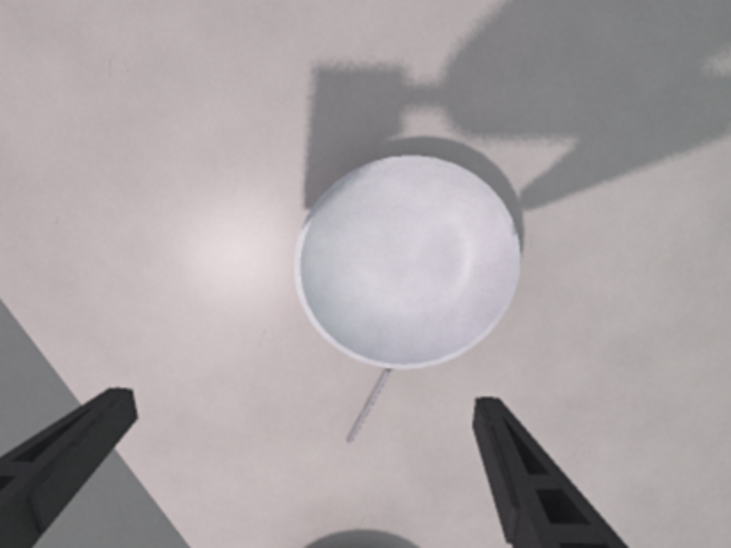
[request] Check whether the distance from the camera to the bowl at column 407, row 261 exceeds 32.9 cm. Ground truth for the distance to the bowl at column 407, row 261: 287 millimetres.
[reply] no
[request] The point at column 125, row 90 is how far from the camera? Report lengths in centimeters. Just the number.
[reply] 25
